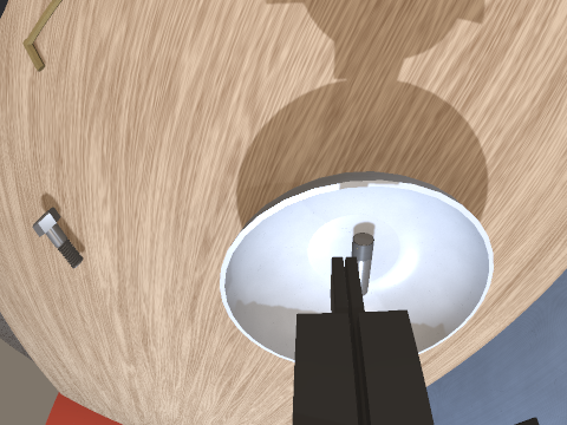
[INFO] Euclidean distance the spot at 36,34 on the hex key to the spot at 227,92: 15.9 centimeters
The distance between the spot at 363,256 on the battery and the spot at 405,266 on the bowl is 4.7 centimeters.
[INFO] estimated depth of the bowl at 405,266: 21.9 centimeters
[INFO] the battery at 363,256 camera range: 20 centimeters
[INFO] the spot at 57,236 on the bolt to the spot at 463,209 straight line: 32.6 centimeters
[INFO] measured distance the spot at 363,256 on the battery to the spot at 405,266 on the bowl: 4.7 centimeters
